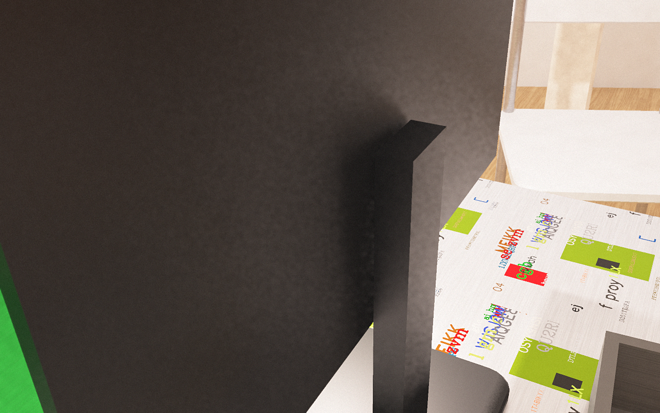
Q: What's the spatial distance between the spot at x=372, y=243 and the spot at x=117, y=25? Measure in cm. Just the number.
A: 26.4
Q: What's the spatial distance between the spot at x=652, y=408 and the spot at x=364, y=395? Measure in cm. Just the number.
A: 24.4
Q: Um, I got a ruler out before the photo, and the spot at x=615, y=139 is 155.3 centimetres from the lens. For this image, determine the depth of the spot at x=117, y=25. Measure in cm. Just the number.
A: 20.7
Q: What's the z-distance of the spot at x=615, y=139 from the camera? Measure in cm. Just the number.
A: 155.3
